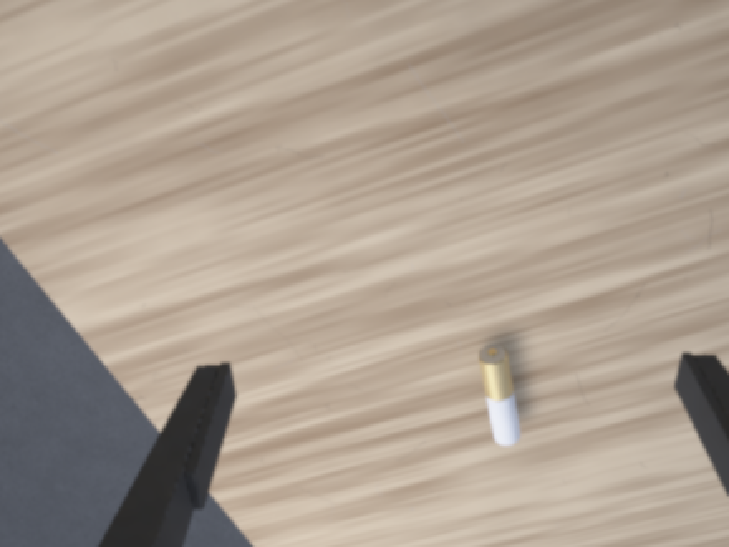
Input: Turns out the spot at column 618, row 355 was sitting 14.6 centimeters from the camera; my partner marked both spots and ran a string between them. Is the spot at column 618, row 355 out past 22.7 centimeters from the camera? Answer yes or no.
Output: No
